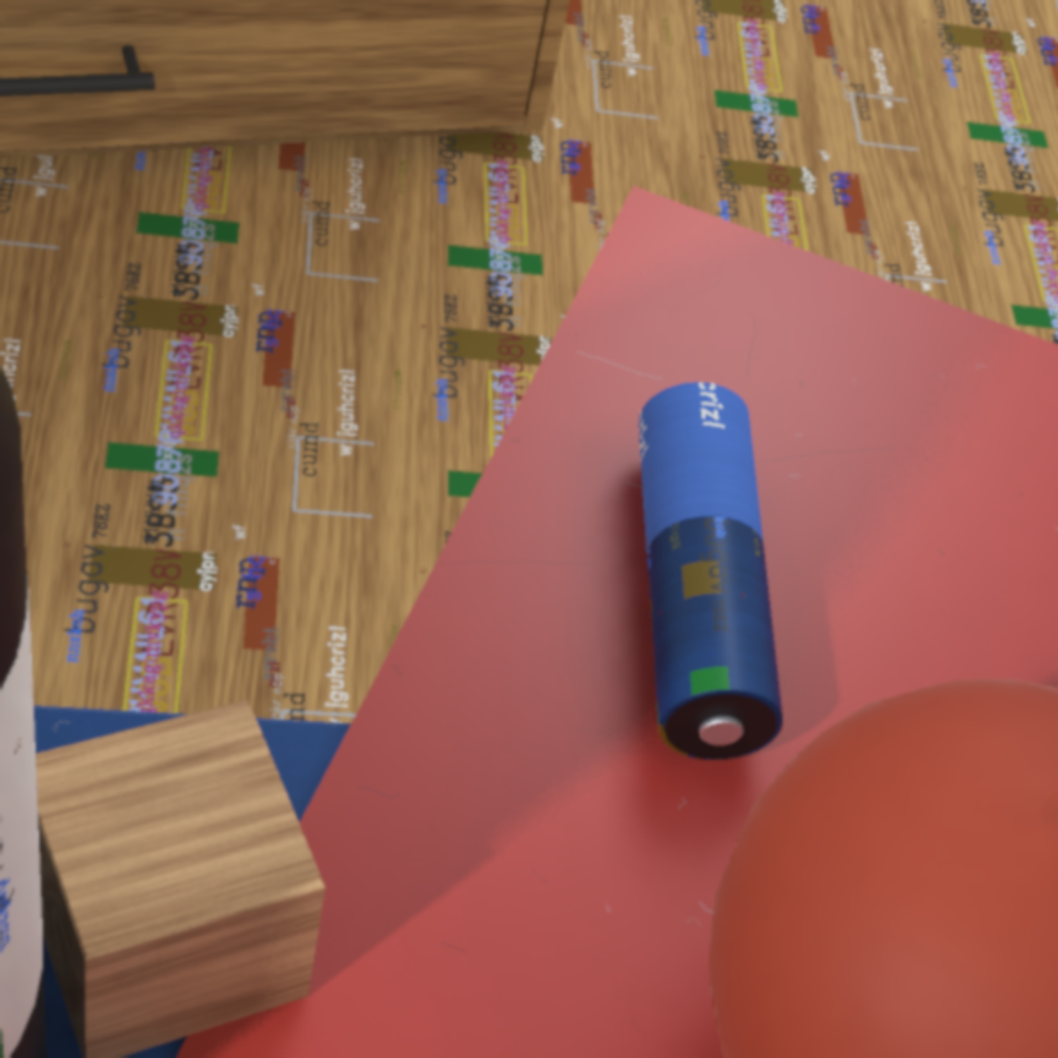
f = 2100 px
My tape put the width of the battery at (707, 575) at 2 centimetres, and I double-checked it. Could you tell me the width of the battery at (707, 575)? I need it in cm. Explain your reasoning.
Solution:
Actual span = 2.0 cm, as given
Answer: 2.0 cm
